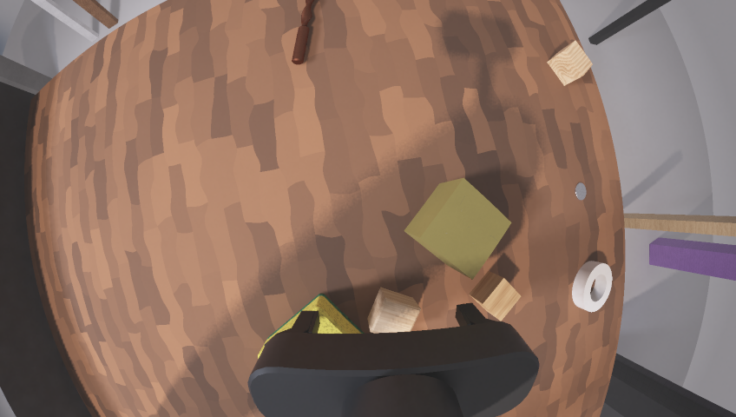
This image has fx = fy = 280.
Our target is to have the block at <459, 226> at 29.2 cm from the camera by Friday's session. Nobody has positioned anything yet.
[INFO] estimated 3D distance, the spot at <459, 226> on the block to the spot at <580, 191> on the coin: 18.2 cm
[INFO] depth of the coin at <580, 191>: 23.6 cm
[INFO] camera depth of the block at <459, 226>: 17.5 cm
